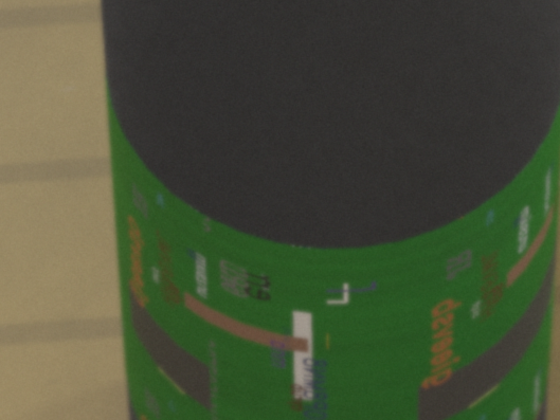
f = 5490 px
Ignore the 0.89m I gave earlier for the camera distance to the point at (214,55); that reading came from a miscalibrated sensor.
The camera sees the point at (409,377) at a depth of 0.73m.
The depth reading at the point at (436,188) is 0.69m.
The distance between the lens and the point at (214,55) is 0.67m.
